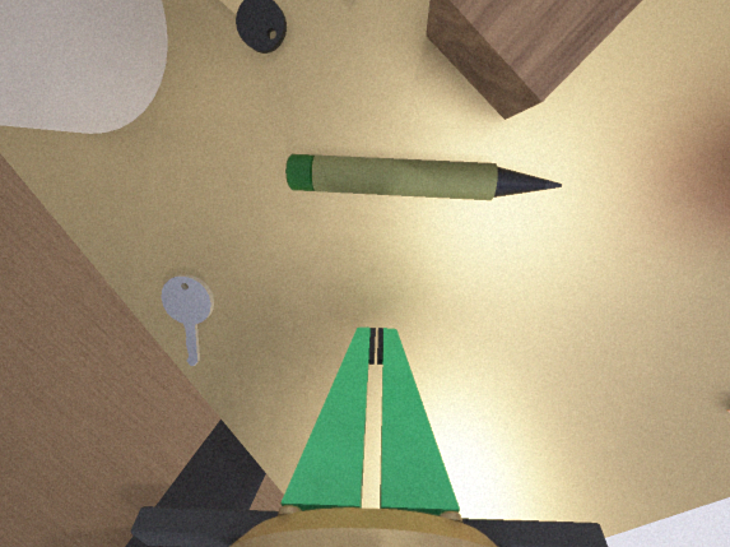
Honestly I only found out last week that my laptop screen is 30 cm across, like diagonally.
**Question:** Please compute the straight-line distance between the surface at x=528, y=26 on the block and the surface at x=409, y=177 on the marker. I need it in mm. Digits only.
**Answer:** 64

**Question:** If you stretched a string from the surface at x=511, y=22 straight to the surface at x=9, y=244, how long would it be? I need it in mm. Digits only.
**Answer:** 1706

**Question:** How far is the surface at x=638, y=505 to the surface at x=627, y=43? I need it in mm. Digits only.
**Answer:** 241

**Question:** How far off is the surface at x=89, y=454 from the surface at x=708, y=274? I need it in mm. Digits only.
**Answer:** 1998

